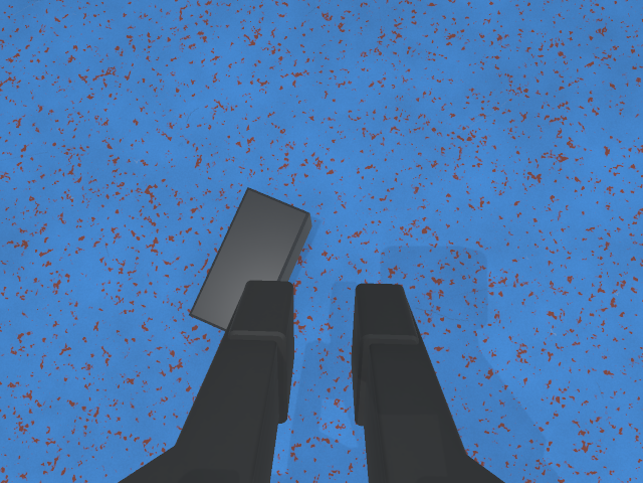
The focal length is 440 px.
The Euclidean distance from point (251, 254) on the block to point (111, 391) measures 10 cm.
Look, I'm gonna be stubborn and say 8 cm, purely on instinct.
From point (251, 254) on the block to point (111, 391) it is 10 cm.
